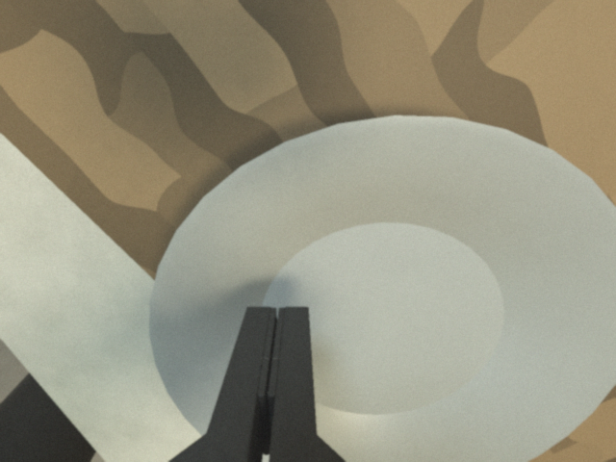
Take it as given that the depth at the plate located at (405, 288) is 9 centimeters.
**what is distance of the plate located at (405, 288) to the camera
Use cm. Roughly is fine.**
9 centimeters

